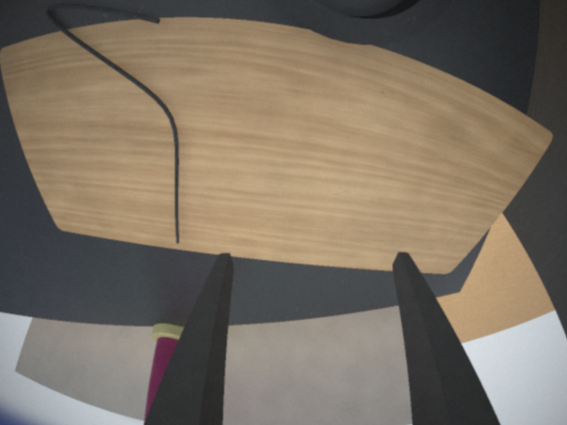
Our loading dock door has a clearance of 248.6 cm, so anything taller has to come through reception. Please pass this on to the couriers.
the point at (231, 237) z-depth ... 26.4 cm
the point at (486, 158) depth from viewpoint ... 19 cm
